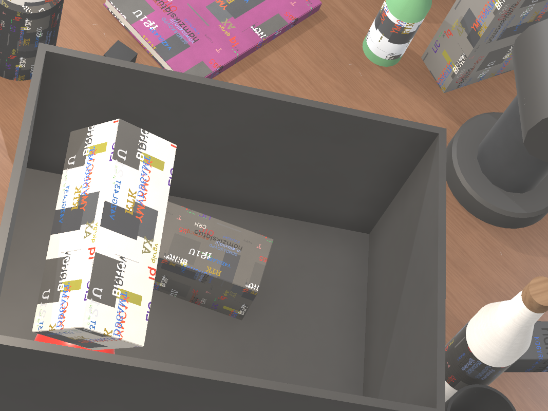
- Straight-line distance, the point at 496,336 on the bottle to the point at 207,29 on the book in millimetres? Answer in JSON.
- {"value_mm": 517}
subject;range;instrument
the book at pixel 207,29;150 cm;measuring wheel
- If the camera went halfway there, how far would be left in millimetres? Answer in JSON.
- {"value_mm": 750}
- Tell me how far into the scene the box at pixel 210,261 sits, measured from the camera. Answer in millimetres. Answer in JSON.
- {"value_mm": 1283}
